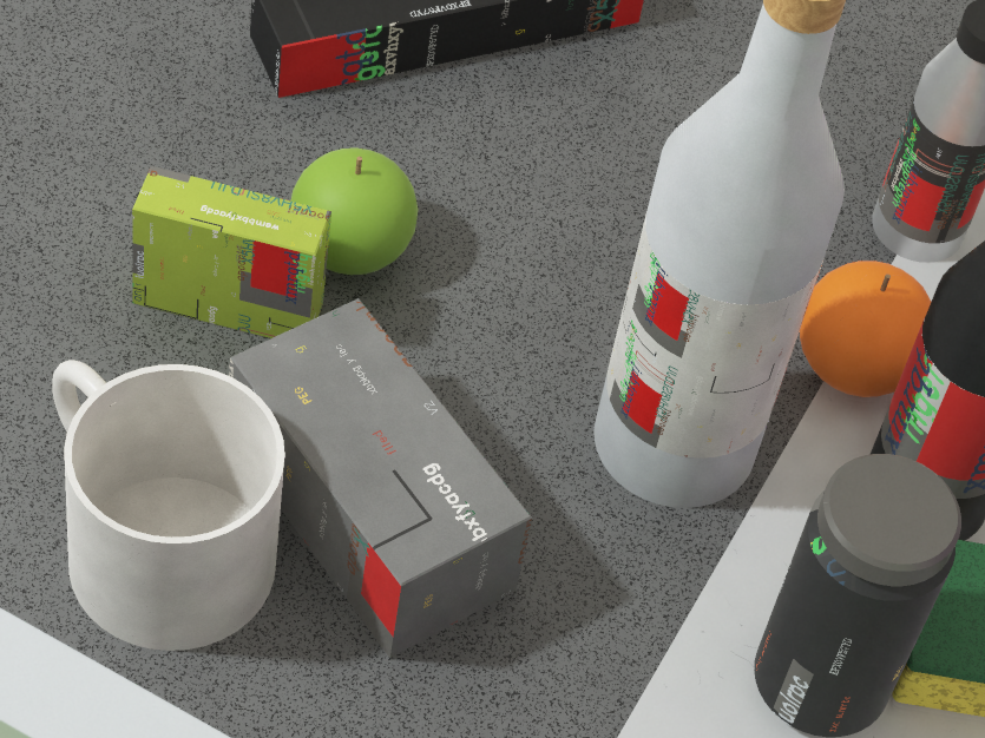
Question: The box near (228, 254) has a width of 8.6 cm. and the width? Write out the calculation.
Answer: True span ≈ 8.6 cm, as given
No estimate is needed, so the answer is 8.6 cm.
